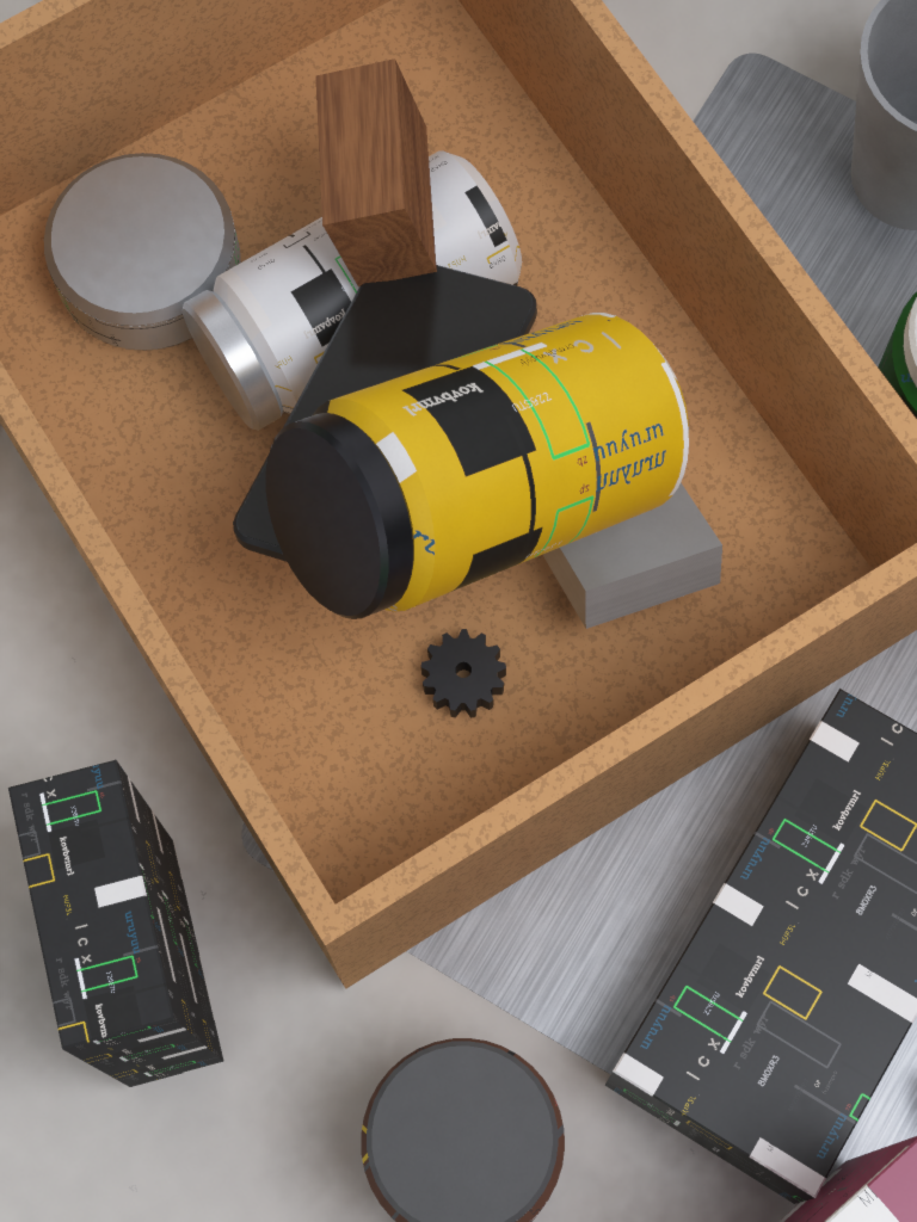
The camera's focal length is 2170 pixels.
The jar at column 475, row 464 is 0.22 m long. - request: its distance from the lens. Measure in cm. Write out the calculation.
Actual span = 22.0 cm (given)
Endpoints: (279, 540), (678, 381)
Apparent span = sqrt((678 - 279)^2 + (540 - 381)^2) = 430 px
Distance = focal length * actual span / apparent span = 2170 * 22.0 / 430 = 111.0 cm
